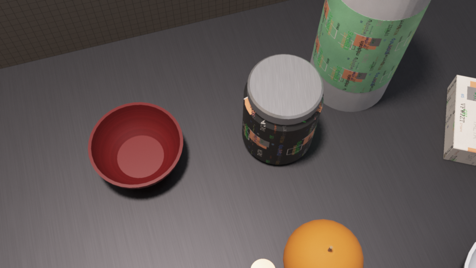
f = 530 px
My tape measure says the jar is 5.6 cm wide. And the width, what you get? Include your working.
Physical size = 5.6 cm (your figure)
So the width is 5.6 cm.
